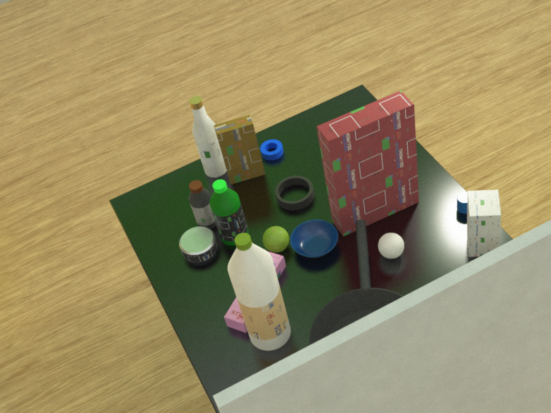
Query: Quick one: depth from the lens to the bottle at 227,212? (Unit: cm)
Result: Somewhere near 185.4 cm.
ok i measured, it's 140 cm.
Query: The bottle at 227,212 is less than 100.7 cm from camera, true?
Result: No.
